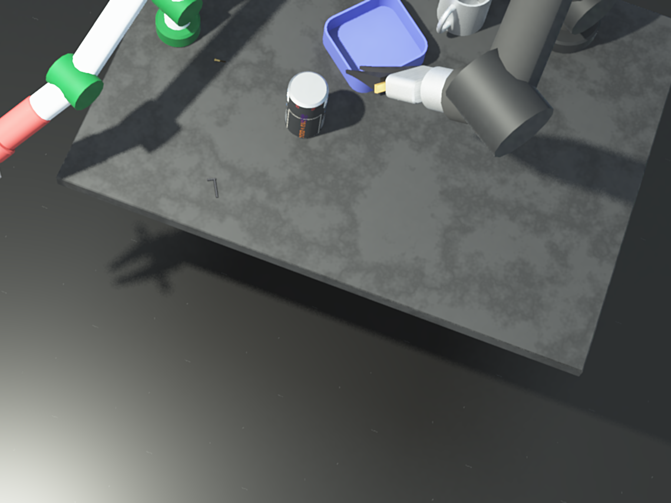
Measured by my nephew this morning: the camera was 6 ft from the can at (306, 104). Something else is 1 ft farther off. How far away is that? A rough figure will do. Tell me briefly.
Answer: Going by the figure you gave, it's 7 ft.
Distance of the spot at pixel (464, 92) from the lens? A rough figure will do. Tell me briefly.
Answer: It's 5 ft away.
